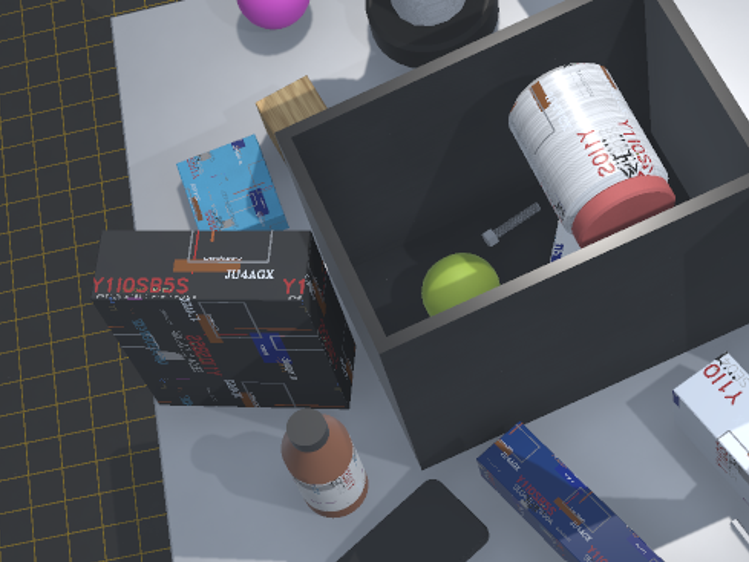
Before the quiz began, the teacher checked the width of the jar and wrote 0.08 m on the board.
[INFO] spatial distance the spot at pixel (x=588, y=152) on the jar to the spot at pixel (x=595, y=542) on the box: 0.29 m
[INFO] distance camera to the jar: 1.35 m
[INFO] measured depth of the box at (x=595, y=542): 1.43 m
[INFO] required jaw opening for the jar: 0.08 m
